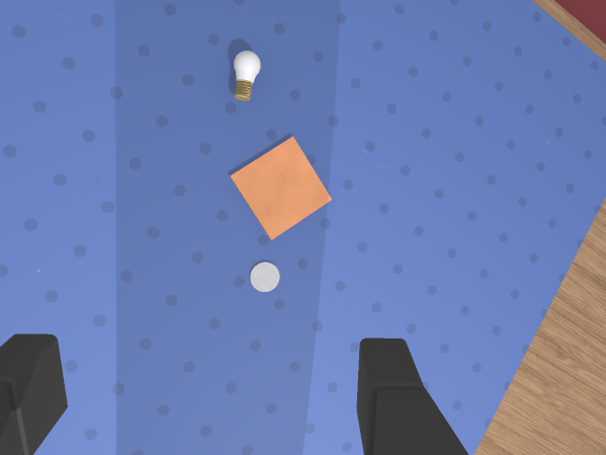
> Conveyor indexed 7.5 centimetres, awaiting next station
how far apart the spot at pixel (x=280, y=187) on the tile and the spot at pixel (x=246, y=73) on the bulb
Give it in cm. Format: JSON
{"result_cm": 8.5}
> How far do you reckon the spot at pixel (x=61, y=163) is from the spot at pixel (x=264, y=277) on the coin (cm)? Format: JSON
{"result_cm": 16.1}
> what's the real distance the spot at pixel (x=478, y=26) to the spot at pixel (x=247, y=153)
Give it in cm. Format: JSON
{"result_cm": 22.2}
